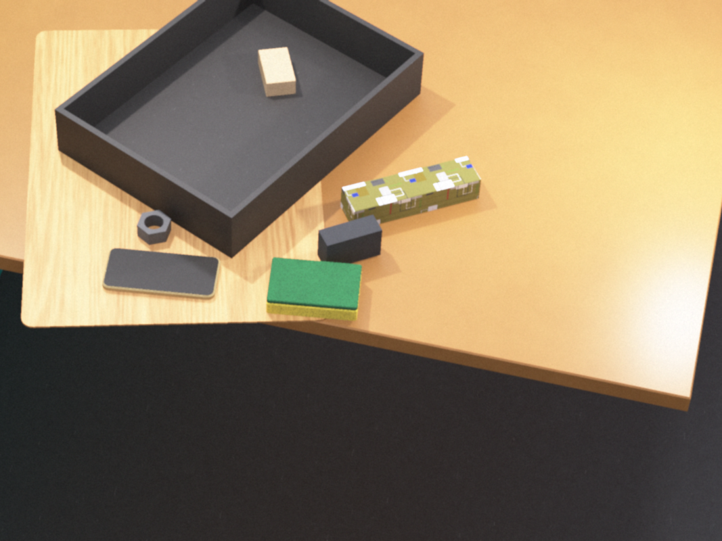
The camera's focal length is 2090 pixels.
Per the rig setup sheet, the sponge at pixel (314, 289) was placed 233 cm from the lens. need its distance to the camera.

233 cm.

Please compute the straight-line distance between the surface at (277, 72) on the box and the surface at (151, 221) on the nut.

Roughly 28 cm.

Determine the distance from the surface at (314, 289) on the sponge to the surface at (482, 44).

Roughly 49 cm.

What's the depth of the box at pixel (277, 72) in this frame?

Roughly 256 cm.

